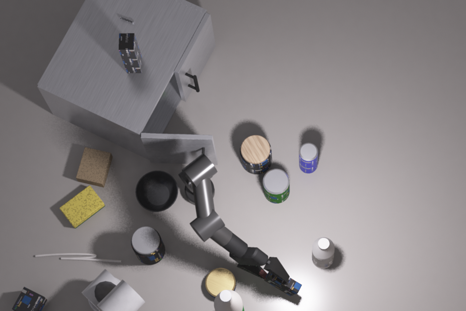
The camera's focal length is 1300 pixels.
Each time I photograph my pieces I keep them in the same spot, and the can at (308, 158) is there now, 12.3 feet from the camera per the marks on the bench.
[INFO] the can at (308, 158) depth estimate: 12.3 feet
